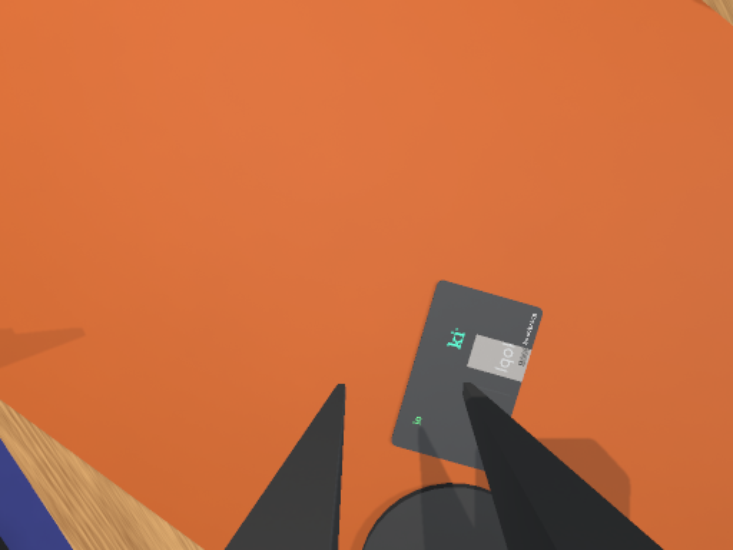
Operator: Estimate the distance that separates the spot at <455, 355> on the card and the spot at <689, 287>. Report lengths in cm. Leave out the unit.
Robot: 12
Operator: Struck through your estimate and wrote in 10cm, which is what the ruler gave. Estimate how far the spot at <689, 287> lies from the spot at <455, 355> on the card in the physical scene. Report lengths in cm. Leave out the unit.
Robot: 10
